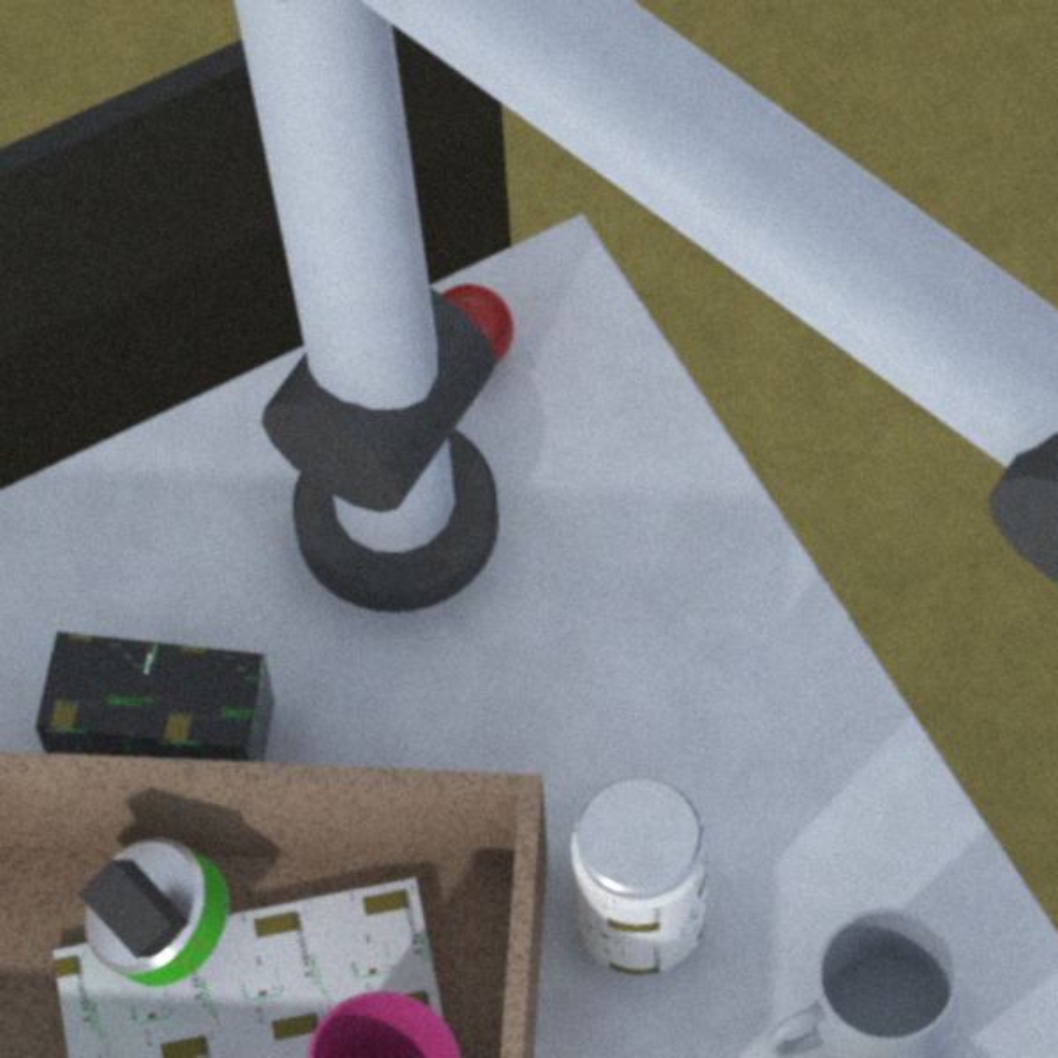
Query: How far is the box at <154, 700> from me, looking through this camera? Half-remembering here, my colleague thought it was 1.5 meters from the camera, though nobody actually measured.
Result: approximately 2.26 meters
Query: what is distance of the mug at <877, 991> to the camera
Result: approximately 2.24 meters
